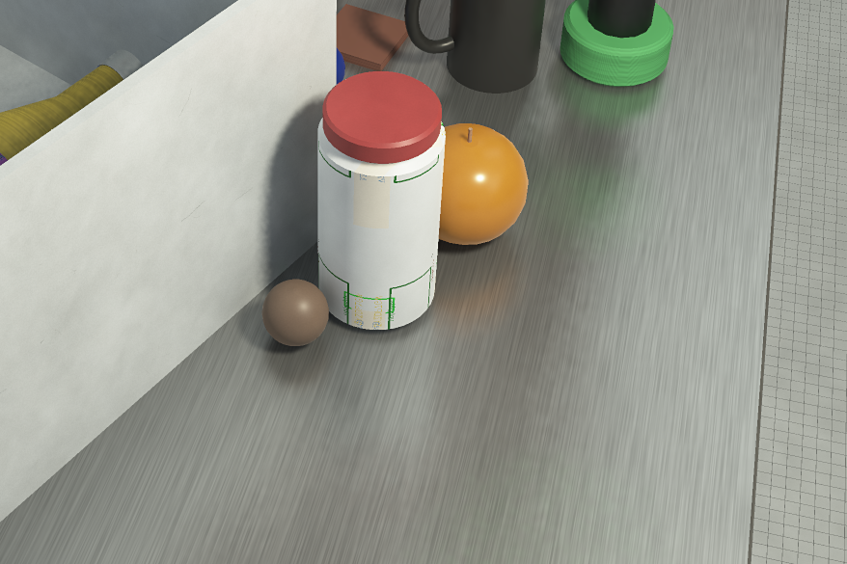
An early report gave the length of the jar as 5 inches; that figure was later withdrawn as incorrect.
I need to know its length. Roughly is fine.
Roughly 6 inches.
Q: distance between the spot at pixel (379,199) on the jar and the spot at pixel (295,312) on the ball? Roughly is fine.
Roughly 4 inches.
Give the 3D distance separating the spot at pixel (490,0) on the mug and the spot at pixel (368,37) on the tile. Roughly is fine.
Roughly 5 inches.
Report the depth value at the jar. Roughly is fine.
Roughly 33 inches.
